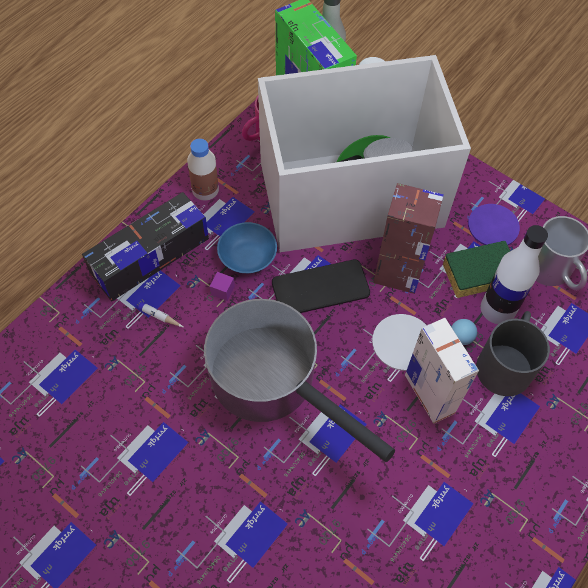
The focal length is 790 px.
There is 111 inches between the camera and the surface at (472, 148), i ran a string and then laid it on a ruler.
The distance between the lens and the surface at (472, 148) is 111 inches.
